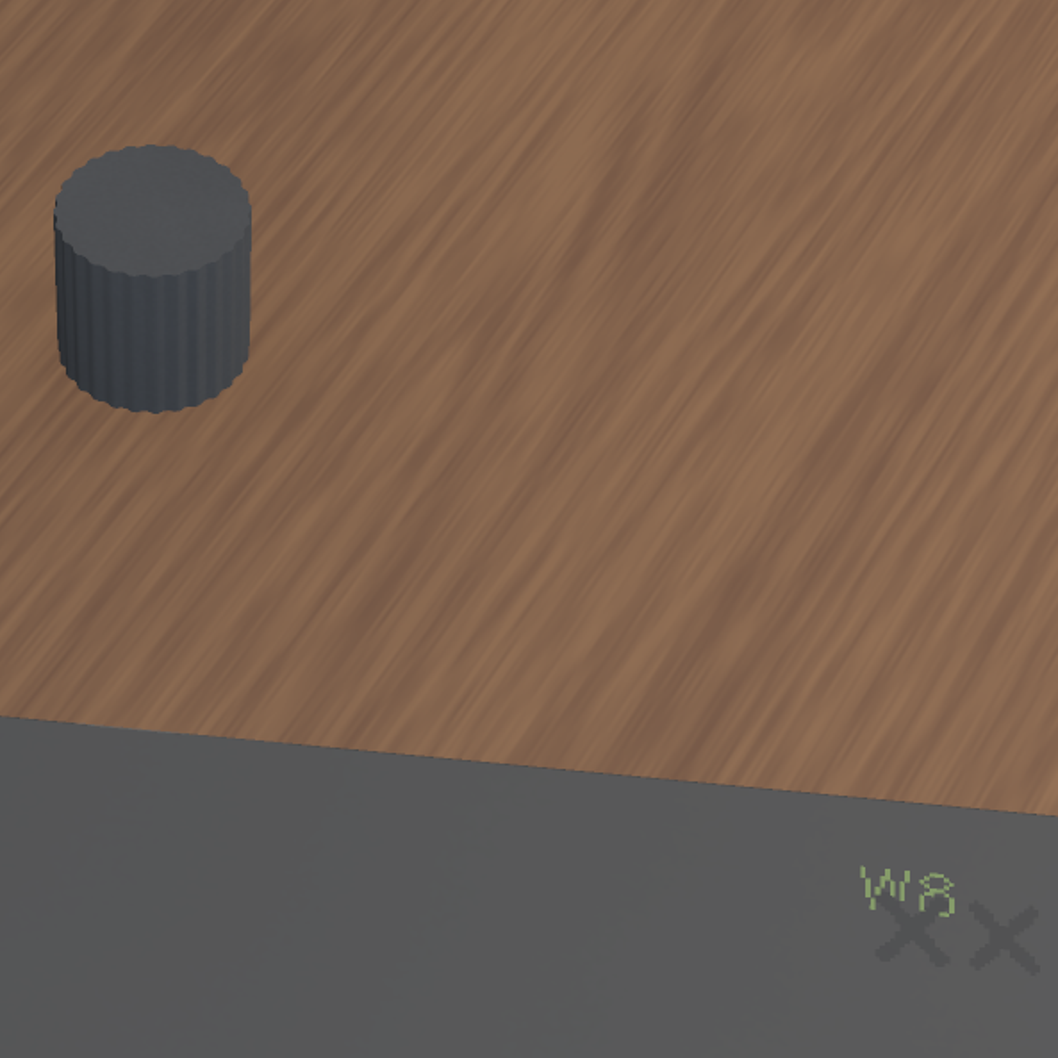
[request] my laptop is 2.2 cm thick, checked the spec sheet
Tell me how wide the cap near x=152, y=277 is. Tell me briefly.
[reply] Looks like 2.6 cm.
